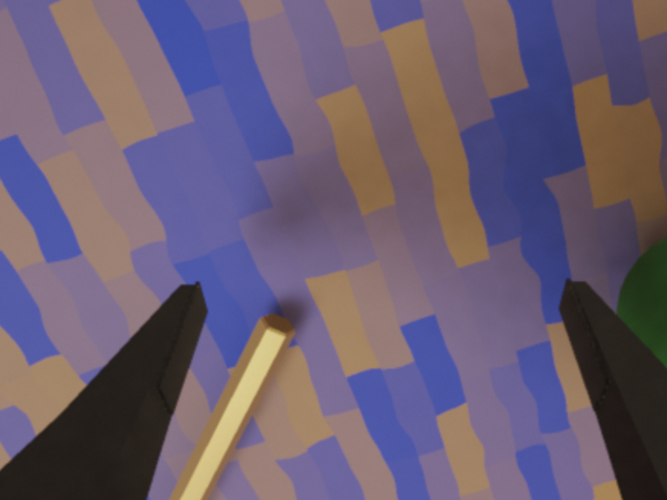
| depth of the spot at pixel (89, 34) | 0.109 m. |
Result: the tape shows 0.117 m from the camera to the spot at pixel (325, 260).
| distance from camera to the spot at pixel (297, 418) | 0.131 m. |
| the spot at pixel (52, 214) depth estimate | 0.114 m. |
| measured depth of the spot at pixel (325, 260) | 0.117 m. |
